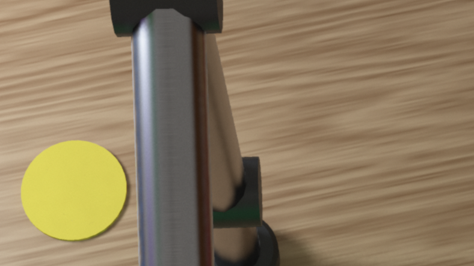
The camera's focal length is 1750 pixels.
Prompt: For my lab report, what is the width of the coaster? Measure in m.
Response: Something like 0.09 m.

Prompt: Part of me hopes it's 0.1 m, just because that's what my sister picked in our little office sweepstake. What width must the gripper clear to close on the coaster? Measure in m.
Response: 0.09 m or so.

